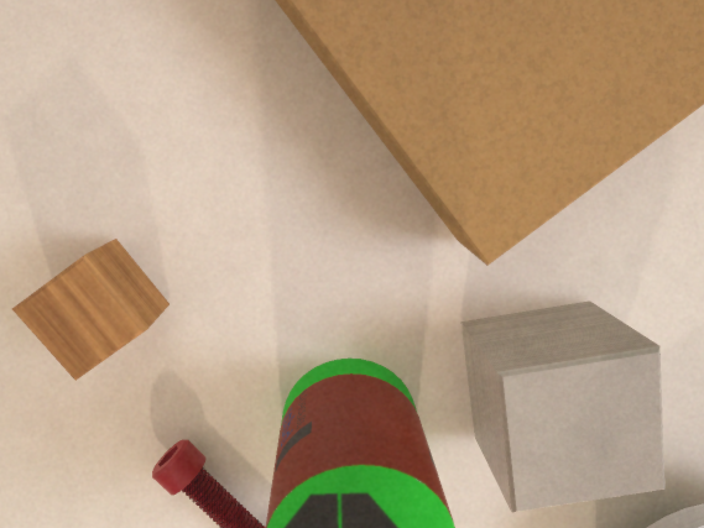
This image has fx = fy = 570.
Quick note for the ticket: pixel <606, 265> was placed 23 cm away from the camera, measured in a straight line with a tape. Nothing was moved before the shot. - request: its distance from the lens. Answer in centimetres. 23
